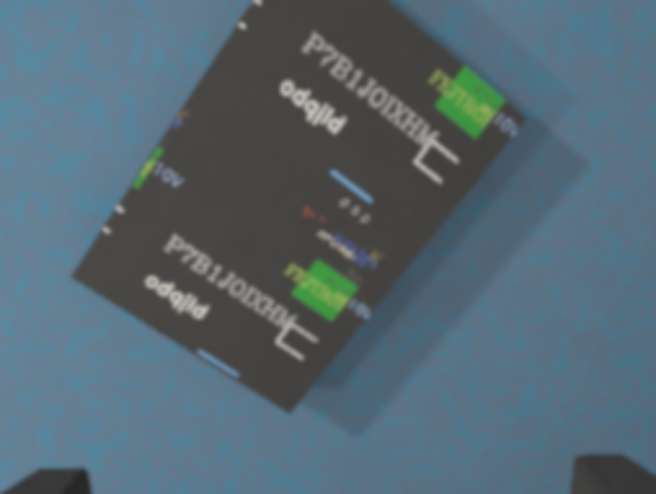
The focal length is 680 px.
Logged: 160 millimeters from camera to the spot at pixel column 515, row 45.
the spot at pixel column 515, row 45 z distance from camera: 160 millimeters
